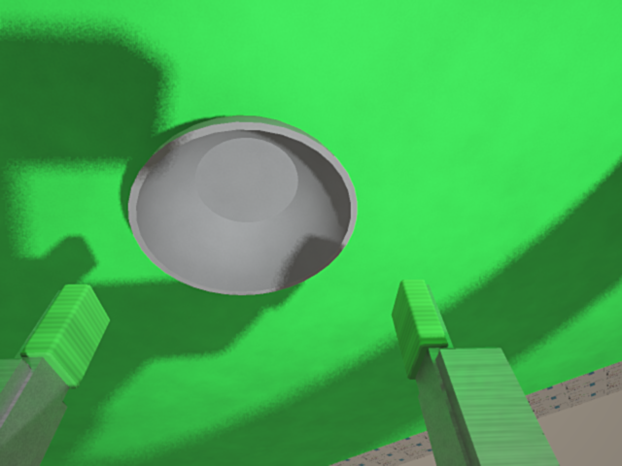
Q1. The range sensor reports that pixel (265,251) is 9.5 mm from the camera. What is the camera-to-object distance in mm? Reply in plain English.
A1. It looks closer to 207 mm, so I'd double-check that 9.5 mm.

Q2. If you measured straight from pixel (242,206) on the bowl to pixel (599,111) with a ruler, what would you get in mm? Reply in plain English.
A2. It's about 206 mm.

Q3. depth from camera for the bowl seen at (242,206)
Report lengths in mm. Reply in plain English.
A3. That's 198 mm.

